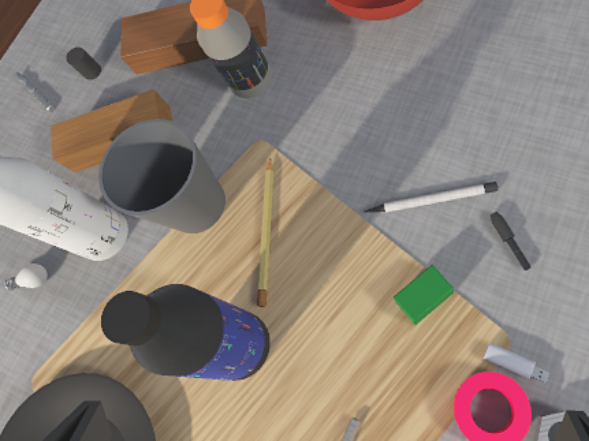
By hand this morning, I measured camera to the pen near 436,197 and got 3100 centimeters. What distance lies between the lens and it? Roughly 44.6 centimeters. The 3100 centimeters figure must have the wrong number or unit.
